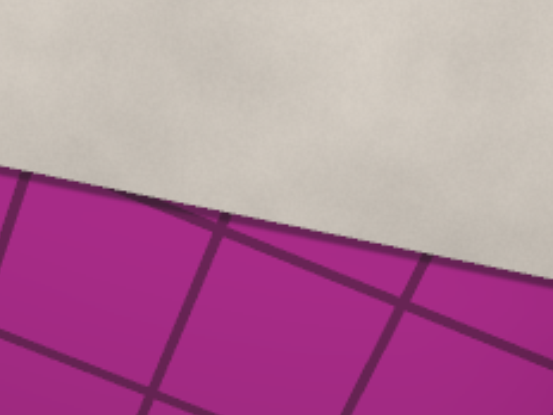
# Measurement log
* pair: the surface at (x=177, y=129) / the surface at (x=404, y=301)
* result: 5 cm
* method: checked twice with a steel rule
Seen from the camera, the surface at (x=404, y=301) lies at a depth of 16 cm.
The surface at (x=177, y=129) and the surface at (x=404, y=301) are 5 cm apart.
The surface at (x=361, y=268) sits 16 cm from the camera.
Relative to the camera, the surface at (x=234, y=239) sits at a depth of 16 cm.
